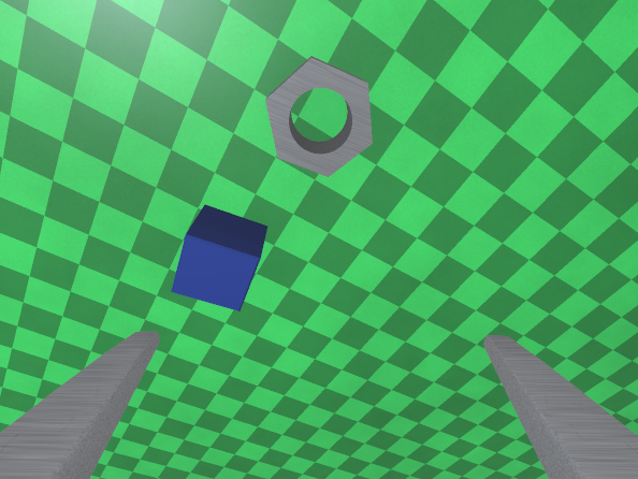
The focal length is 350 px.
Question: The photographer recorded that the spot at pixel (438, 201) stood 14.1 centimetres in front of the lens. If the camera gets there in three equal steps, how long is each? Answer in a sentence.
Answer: That would be 4.7 centimetres.

